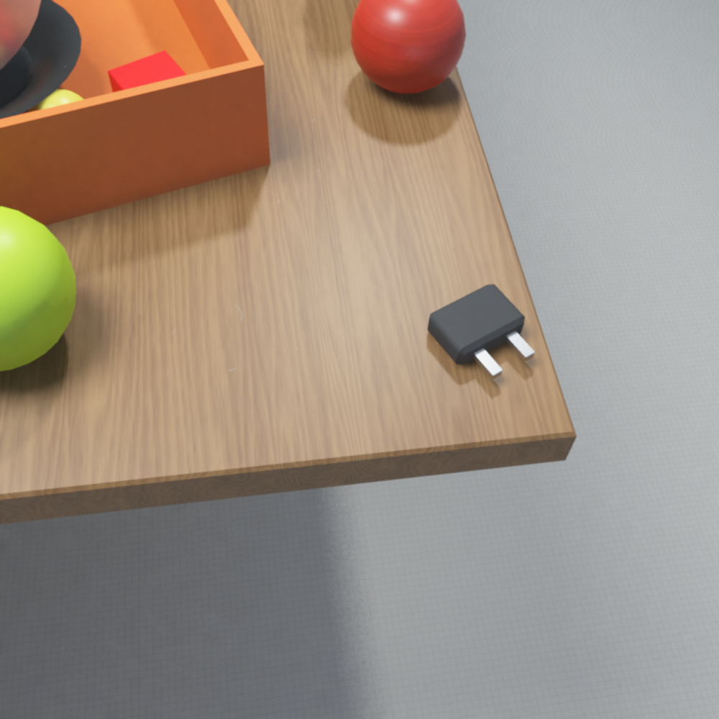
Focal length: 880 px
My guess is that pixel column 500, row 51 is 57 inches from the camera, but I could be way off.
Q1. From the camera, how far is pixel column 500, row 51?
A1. 81.6 inches

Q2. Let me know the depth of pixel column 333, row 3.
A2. 26 inches

